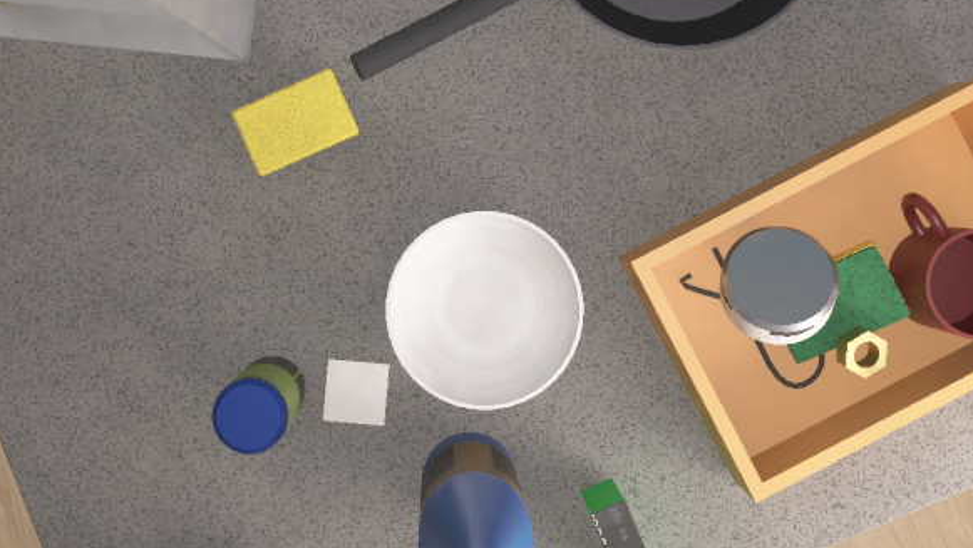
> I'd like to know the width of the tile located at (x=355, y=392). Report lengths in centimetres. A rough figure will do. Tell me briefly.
roughly 5 cm
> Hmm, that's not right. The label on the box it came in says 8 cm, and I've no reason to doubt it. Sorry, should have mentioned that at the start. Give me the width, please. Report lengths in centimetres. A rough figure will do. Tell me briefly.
That's given as 8 cm.
